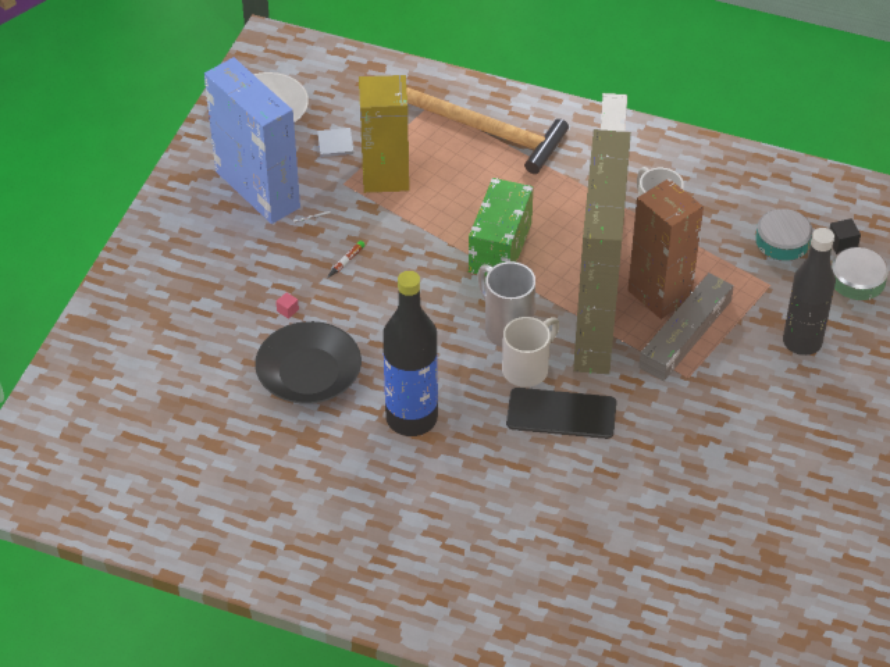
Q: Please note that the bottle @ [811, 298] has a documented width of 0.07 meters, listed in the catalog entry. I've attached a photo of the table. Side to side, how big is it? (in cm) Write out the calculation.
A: Actual size ≈ 7.0 cm (as stated)
Answer: 7.0 cm
